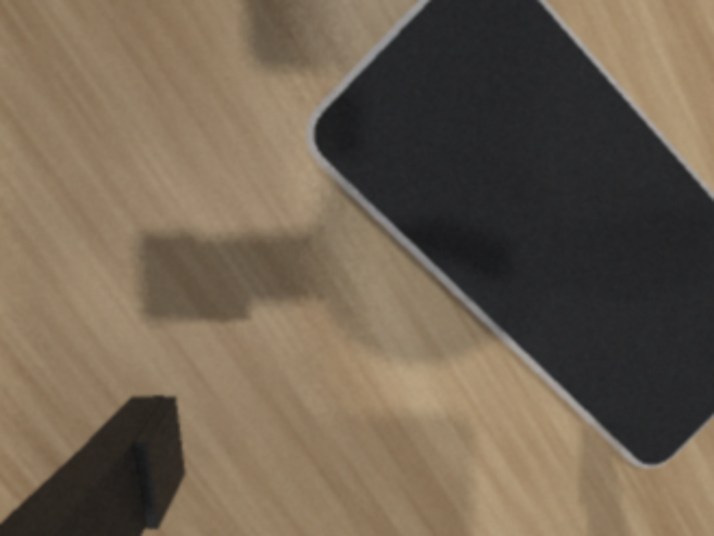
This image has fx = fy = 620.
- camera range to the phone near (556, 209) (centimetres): 17.6
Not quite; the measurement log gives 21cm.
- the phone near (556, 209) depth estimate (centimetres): 21
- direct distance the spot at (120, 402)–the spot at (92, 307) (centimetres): 3.5
